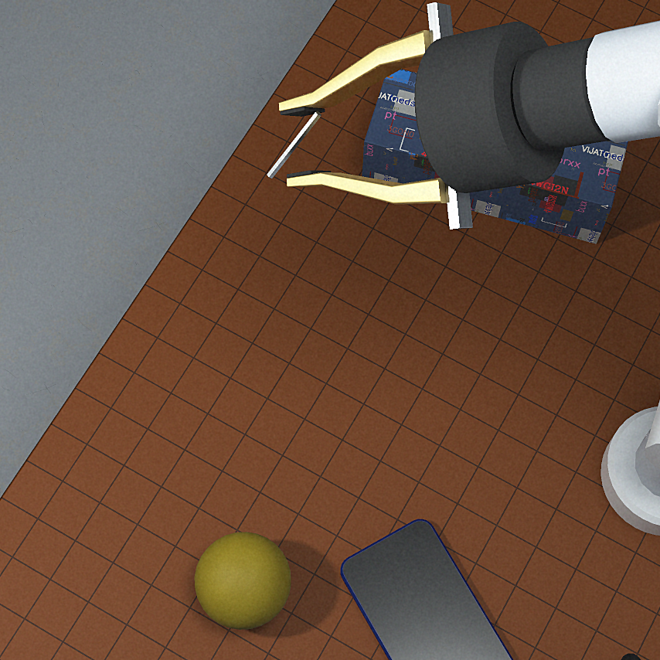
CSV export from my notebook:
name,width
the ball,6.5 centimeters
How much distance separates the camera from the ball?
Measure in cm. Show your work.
Real size: about 6.5 cm (as stated)
Edge pixels: (195, 580), (290, 580)
Size in the image = 290 - 195 = 95 px
Focal length: about 1480 px
Distance = focal length * real size / size in the image = 1480 * 6.5 / 95 = 101.3 cm
